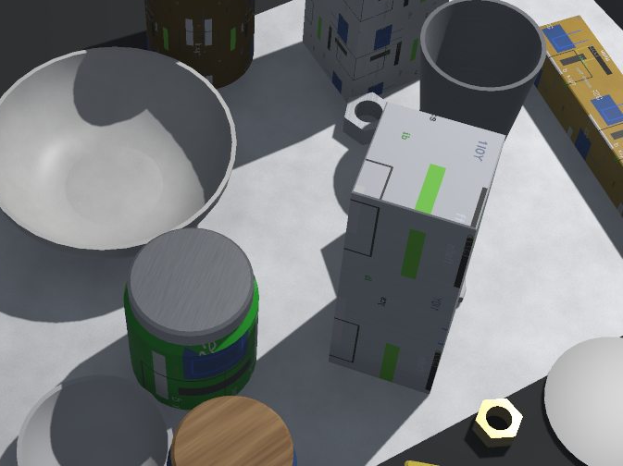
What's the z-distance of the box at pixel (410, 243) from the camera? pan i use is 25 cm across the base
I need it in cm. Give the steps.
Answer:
Actual span ≈ 6.8 cm
Endpoints: (346, 230), (467, 264)
Span in the image = √((467 - 346)² + (264 - 230)²) = 126 px
Focal length ≈ 1290 px
Distance from the camera = focal length × actual span / span in the image = 1290 × 6.8 / 126 = 69.6 cm
